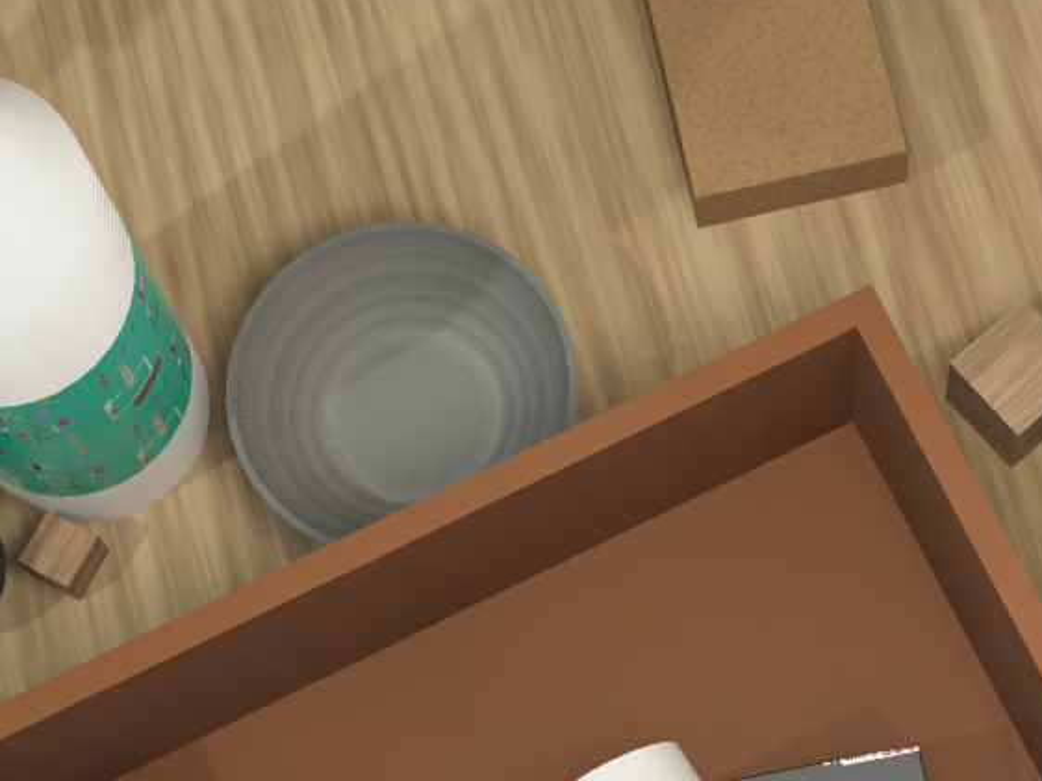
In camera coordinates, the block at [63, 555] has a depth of 1.3 m.
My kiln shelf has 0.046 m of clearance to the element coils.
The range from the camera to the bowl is 1.3 m.
